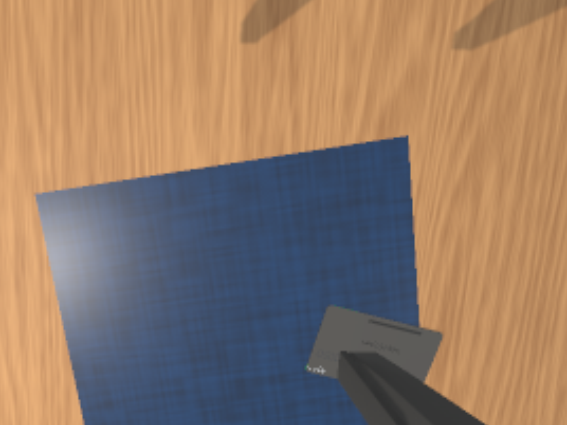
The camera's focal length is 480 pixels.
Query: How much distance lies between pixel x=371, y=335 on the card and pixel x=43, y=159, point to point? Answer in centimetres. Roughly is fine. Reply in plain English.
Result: The distance from pixel x=371, y=335 on the card to pixel x=43, y=159 is 27 centimetres.
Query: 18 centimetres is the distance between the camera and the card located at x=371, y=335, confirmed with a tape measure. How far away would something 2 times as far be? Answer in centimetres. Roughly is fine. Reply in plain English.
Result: That comes to 36 centimetres.
